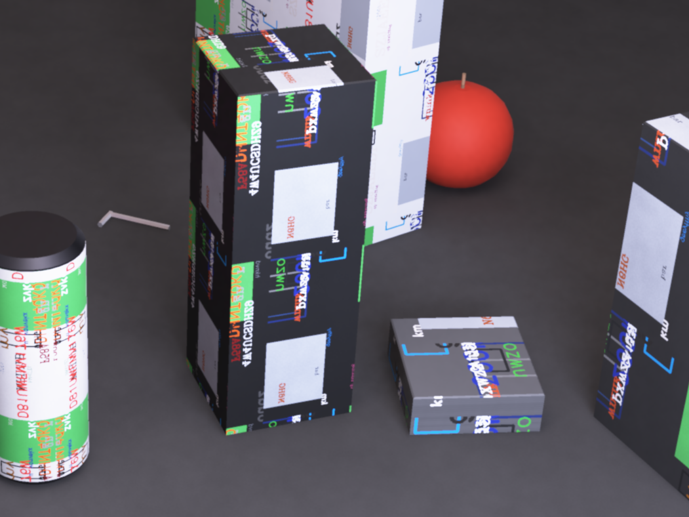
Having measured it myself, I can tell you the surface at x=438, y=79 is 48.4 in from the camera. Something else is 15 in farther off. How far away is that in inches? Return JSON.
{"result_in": 63.4}
